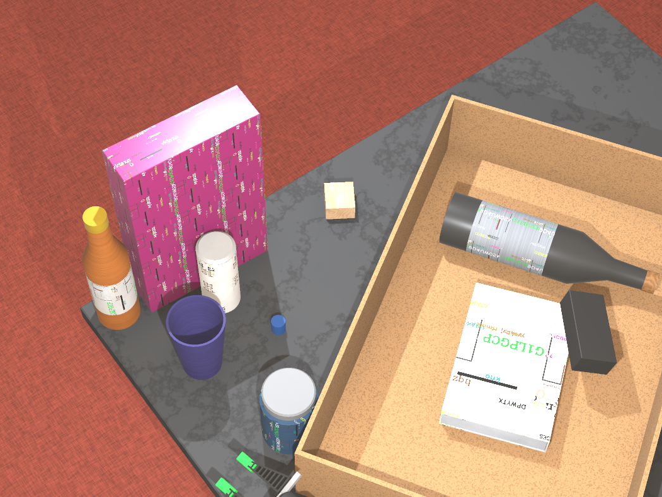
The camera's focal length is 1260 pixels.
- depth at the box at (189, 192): 1.6 m
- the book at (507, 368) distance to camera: 1.7 m
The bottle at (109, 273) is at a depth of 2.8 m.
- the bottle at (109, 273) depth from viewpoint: 2.8 m
